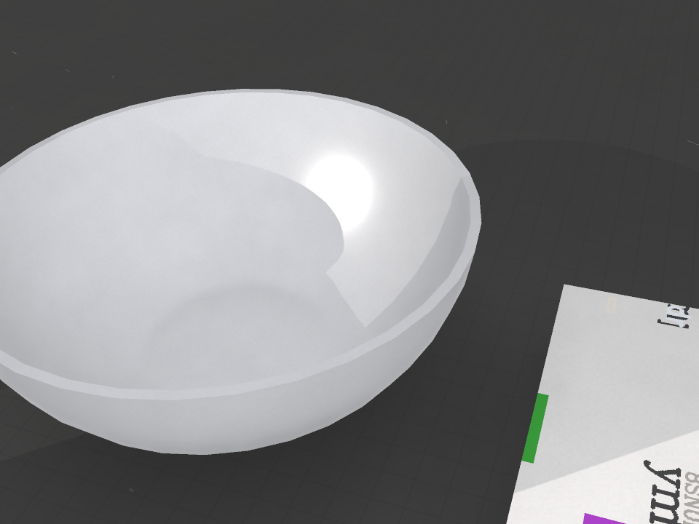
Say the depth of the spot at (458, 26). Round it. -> The camera depth at the spot at (458, 26) is 51 cm.
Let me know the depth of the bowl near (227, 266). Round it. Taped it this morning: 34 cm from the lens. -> The bowl near (227, 266) is at a depth of 34 cm.
